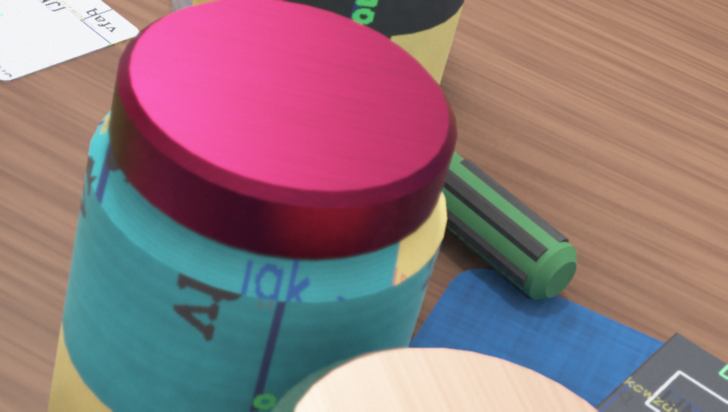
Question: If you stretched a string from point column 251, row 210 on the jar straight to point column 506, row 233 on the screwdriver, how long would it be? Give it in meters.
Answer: 0.214 m.

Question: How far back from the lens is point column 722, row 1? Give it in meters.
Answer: 0.668 m.

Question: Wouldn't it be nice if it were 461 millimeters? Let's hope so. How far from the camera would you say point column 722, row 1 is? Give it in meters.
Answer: 0.668 m.

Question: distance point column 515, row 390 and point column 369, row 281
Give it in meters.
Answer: 0.033 m.

